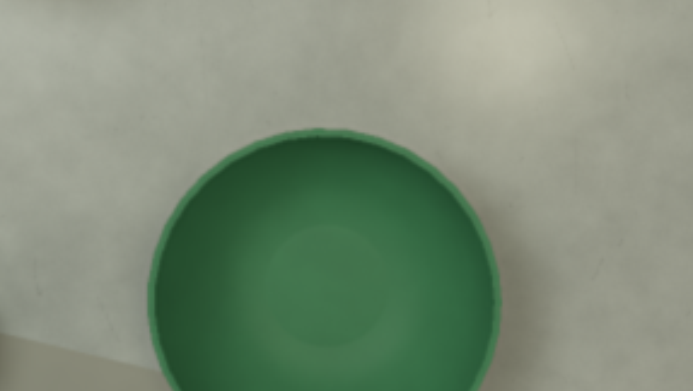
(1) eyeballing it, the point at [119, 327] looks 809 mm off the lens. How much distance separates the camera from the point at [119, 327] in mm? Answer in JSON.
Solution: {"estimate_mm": 415}
